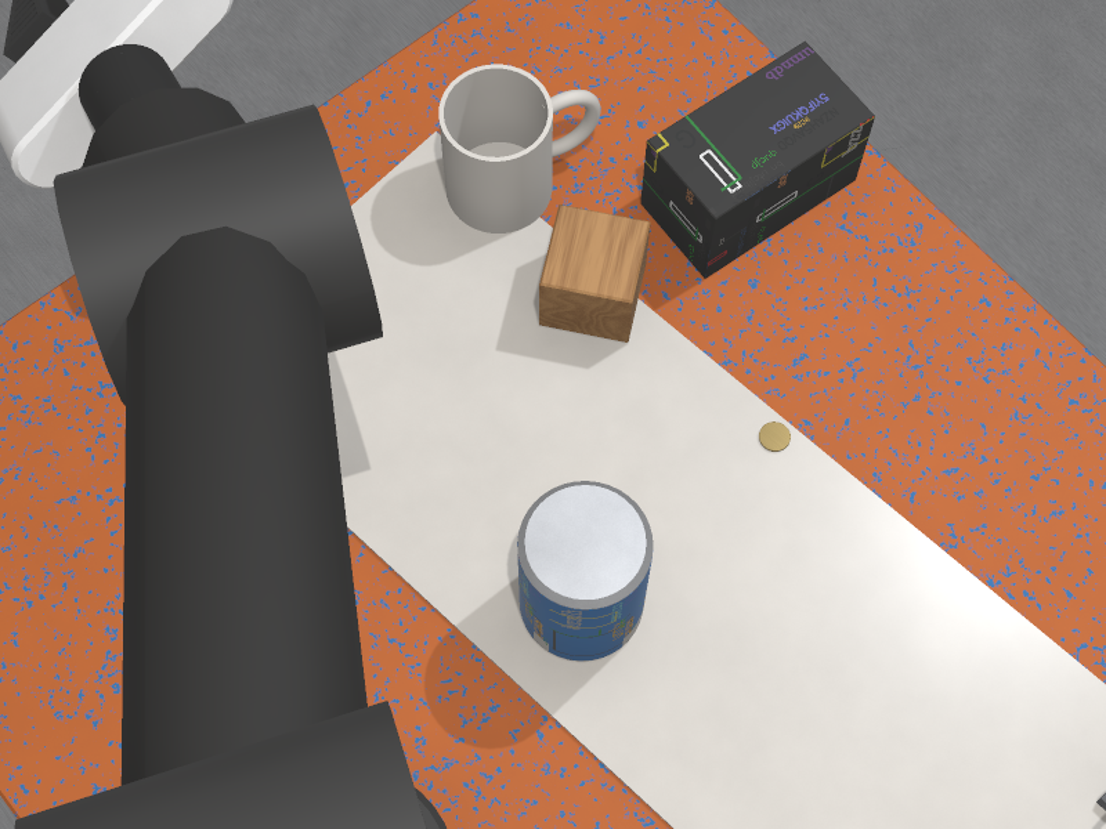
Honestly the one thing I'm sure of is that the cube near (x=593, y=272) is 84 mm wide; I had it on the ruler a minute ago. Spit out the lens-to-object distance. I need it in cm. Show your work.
Physical size ≈ 8.4 cm (your figure)
Edges: (545, 263), (641, 282)
Size in pixels = √((641 - 545)² + (282 - 263)²) = 98 px
Focal length ≈ 1820 px
Depth = focal length × physical size / size in pixels = 1820 × 8.4 / 98 = 156.0 cm
